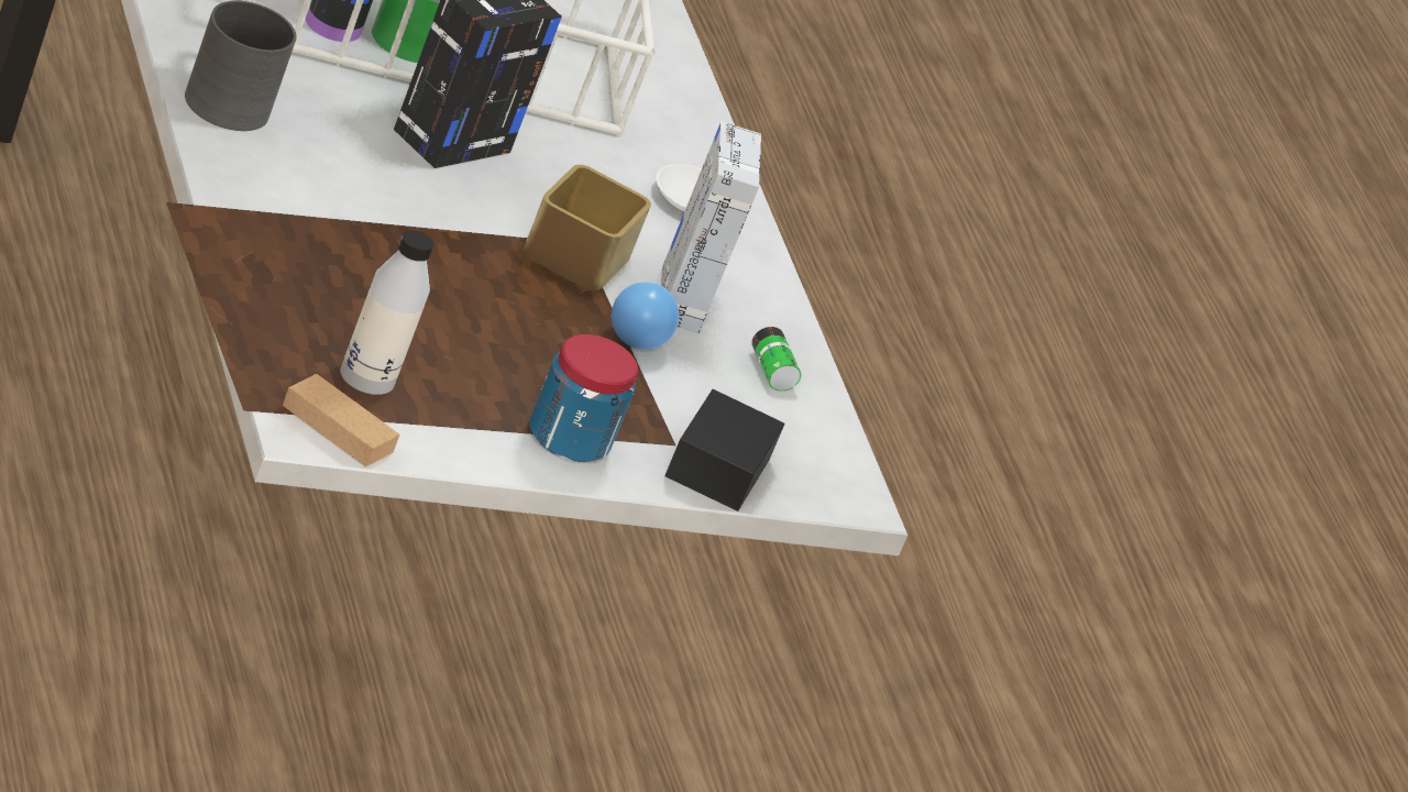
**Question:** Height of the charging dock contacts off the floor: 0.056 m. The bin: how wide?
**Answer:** Around 0.1 m.

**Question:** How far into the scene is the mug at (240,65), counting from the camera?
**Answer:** Around 5.09 m.

